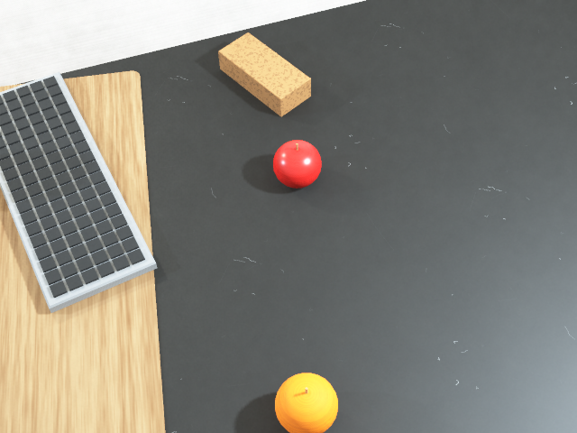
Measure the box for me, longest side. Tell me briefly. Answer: Estimated 13.2 centimetres.
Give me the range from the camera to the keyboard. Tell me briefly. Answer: 104.4 centimetres, roughly.
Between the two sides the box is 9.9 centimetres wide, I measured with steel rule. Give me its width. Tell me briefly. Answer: 9.9 centimetres wide.
